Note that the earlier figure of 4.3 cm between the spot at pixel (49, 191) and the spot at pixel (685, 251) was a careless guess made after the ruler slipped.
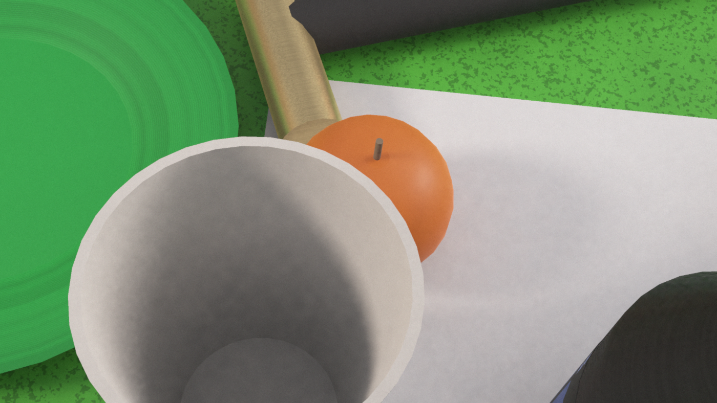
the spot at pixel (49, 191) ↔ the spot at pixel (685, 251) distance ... 25.2 cm
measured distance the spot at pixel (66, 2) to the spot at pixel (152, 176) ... 19 cm
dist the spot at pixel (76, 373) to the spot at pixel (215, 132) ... 10.5 cm
